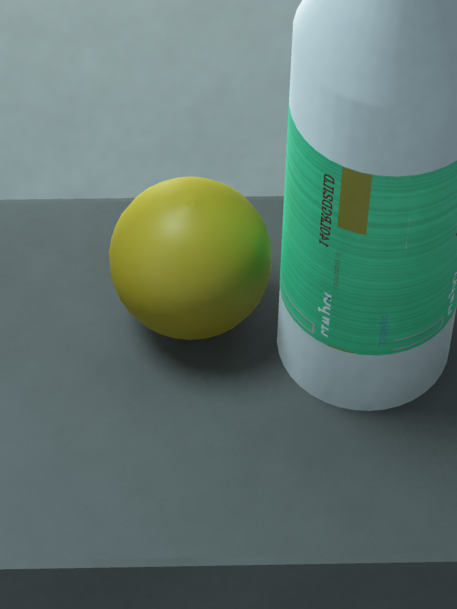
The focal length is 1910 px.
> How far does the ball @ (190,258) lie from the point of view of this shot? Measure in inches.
That's 31 in.
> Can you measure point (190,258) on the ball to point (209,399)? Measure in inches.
Just about 2.7 in.
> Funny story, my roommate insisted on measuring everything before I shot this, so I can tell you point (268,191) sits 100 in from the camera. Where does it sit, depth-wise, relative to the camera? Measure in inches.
100 in.
